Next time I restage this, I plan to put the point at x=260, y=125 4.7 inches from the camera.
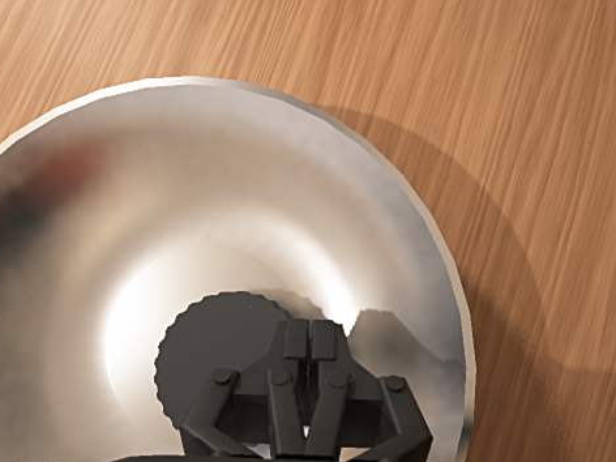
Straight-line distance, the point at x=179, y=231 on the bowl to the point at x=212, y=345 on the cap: 2 inches.
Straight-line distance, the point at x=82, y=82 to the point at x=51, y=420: 5.7 inches.
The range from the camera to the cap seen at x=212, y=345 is 6 inches.
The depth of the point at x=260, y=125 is 6 inches.
